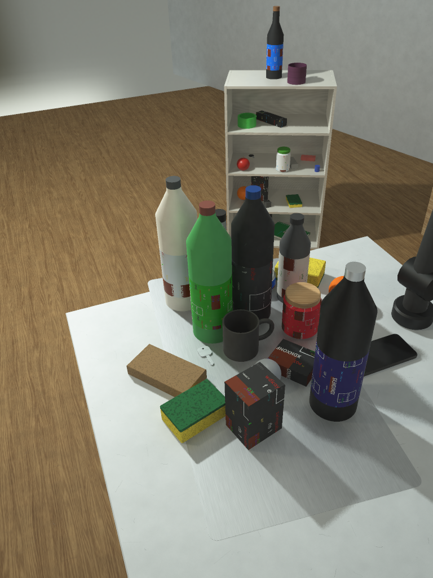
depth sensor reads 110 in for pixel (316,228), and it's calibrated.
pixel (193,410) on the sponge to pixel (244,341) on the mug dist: 6.9 in
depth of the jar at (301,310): 39.2 in
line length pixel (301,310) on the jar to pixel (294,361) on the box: 4.1 in
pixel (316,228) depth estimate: 110 in
